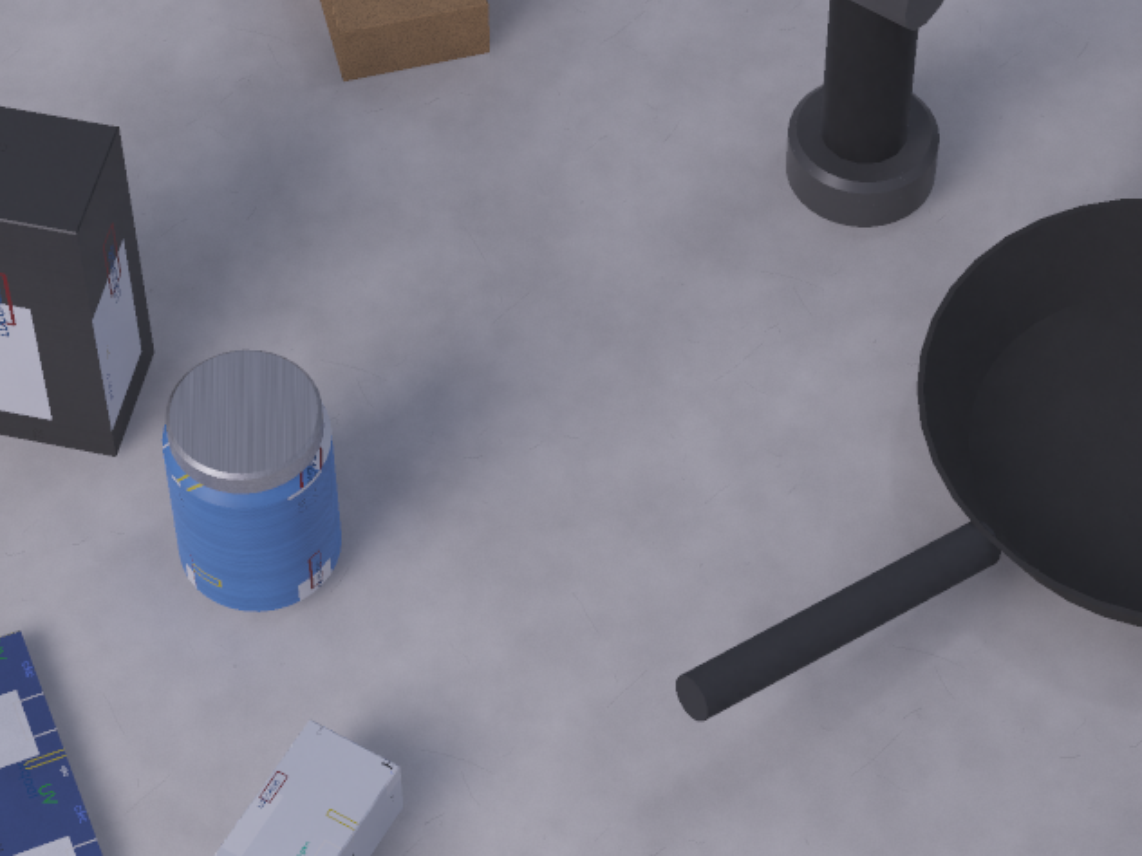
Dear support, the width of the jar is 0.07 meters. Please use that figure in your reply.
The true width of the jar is 0.07 meters.
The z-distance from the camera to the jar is 1.49 meters.
